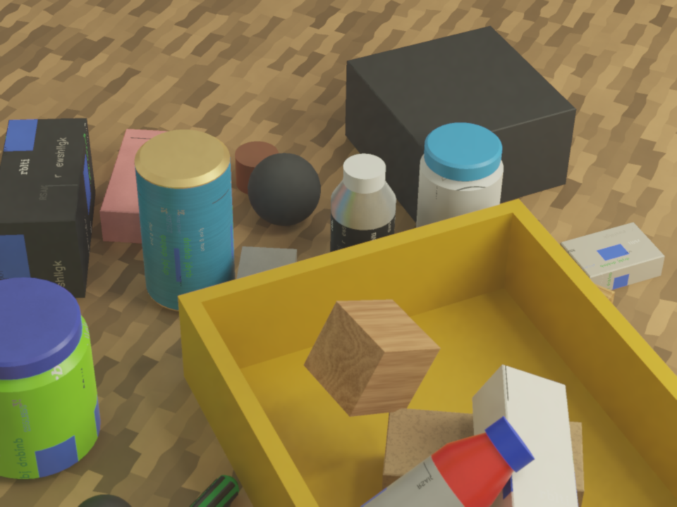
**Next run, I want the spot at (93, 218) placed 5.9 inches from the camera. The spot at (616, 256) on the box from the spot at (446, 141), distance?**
Around 6.1 inches, point to point.

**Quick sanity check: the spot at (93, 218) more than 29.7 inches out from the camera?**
Yep

